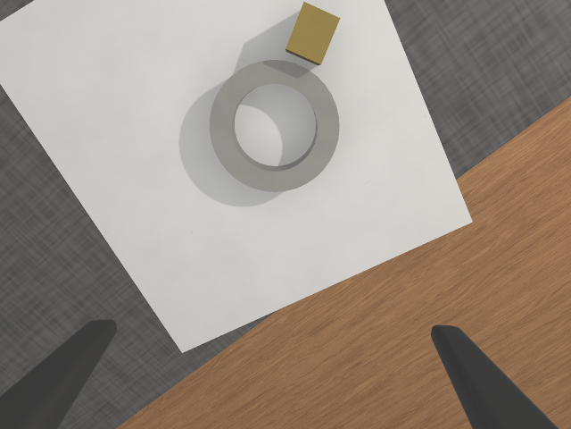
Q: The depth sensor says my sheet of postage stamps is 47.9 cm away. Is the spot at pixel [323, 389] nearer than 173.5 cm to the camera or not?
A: yes
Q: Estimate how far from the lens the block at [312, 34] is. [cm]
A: 34.4 cm
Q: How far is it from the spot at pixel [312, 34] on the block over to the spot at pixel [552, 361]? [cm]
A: 125.6 cm
